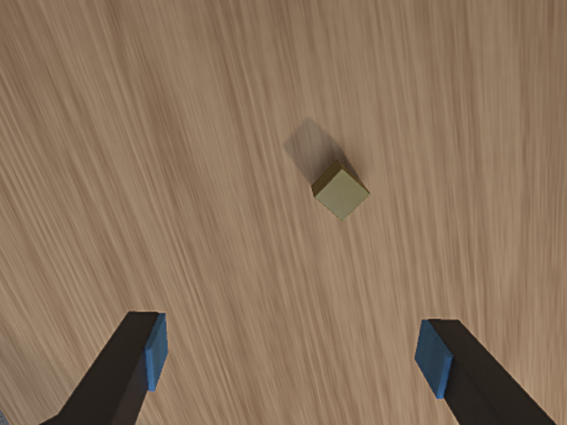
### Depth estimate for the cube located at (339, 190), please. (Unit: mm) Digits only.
207

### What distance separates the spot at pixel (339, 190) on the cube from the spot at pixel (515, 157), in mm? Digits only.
104

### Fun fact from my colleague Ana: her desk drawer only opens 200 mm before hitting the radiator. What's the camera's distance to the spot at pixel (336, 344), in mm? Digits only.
270

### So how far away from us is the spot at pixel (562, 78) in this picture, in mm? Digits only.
210

